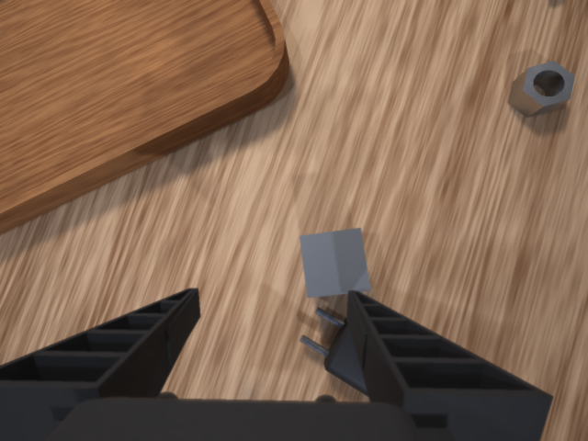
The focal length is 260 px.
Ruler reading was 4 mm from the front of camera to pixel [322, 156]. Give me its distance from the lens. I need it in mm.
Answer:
It looks closer to 180 mm, so I'd double-check that 4 mm.
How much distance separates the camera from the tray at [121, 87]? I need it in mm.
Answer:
201 mm.
